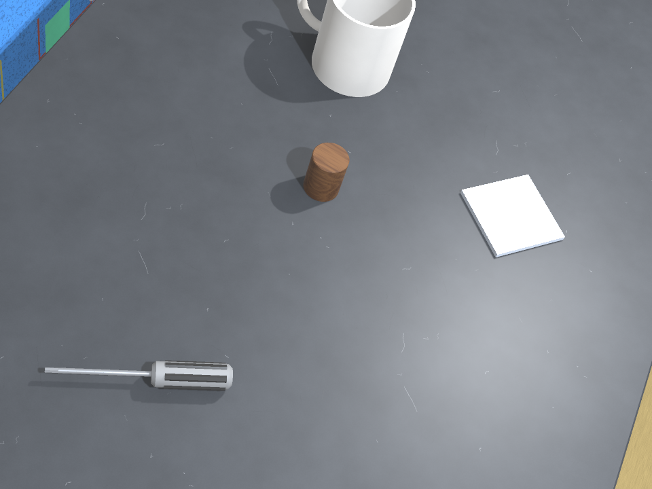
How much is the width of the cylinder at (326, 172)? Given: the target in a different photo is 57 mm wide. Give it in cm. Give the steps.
Depth ≈ 93.3 cm
Endpoints: (308, 166), (343, 177)
Size in the image = √((343 - 308)² + (177 - 166)²) = 37 px
Focal length ≈ 1060 px
Physical size = depth · size in the image / focal length = 93.3 · 37 / 1060 = 3.3 cm
